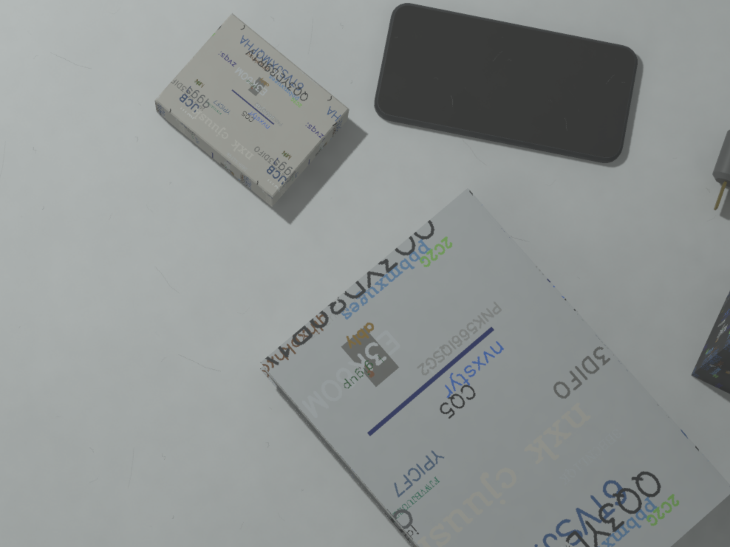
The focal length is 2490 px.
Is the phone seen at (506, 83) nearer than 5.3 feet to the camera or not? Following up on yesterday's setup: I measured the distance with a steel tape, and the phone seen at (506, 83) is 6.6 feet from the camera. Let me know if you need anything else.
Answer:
No.
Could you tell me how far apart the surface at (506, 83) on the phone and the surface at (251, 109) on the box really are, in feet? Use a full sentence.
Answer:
The distance from the surface at (506, 83) on the phone to the surface at (251, 109) on the box is 0.7 feet.
